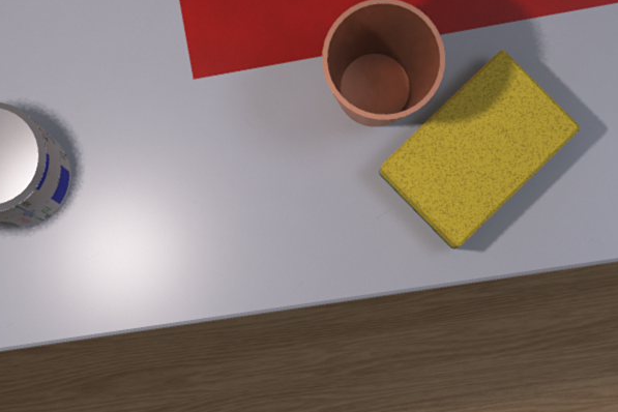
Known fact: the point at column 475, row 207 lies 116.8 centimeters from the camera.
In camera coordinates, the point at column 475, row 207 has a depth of 116.8 centimeters.
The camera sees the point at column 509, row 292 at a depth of 185.8 centimeters.
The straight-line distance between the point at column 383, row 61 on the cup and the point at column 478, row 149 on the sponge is 9.8 centimeters.
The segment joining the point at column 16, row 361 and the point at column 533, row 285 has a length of 56.7 centimeters.
